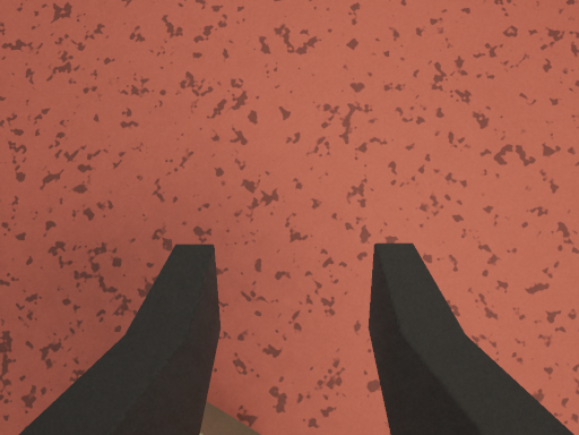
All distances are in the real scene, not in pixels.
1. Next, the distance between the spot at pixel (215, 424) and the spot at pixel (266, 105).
0.115 meters
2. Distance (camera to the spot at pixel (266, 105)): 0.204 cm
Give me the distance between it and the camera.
0.204 cm can't be right. It looks like about 0.204 meters.
